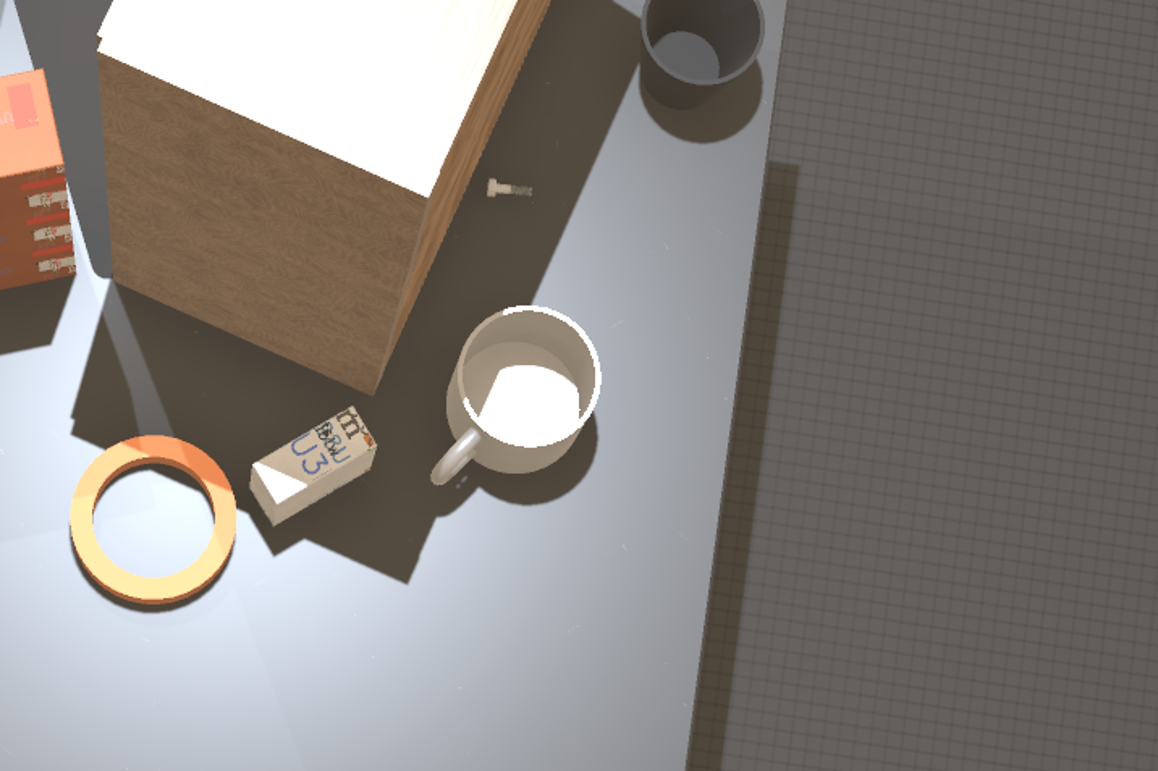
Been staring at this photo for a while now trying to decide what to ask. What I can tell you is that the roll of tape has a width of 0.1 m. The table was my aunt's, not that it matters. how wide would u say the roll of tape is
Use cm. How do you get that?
Actual size = 10.0 cm (your figure)
So the width is 10.0 cm.
